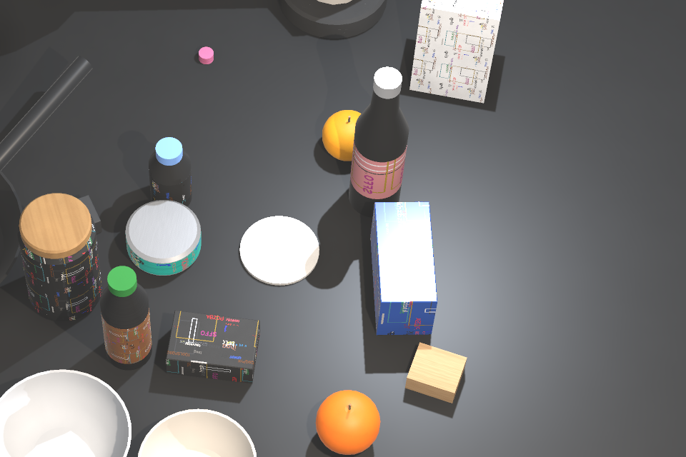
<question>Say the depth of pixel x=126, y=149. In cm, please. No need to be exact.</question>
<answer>~219 centimetres</answer>
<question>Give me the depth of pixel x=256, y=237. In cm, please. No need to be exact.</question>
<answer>~213 centimetres</answer>
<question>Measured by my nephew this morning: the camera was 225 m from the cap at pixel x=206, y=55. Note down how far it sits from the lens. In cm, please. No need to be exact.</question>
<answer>225 m can't be right. It looks like about 225 centimetres.</answer>
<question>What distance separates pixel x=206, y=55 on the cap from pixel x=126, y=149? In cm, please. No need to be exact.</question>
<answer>~16 centimetres</answer>
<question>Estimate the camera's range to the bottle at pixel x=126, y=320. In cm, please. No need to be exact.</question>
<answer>~194 centimetres</answer>
